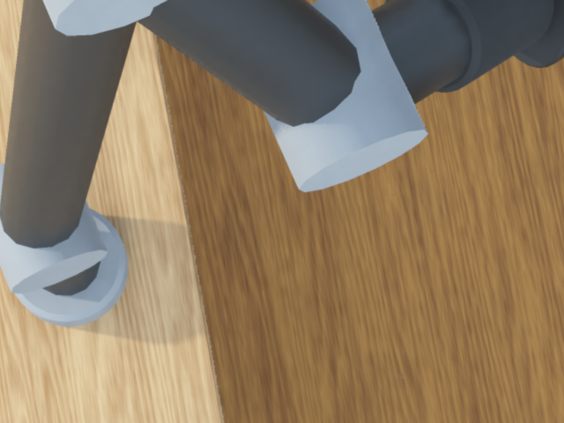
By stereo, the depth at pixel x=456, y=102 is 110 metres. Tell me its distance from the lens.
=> That 110 metres doesn't fit this picture. I'd estimate 2.009 metres.
